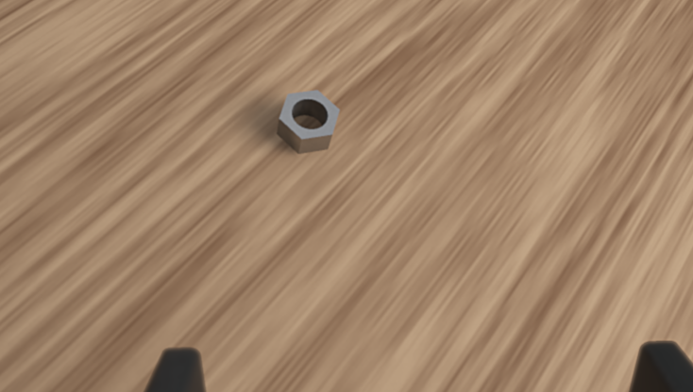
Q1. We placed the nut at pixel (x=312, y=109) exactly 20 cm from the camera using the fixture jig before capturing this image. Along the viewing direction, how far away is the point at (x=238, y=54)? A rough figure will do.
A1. about 21 cm

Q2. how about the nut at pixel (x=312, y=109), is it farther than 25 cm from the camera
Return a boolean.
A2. false

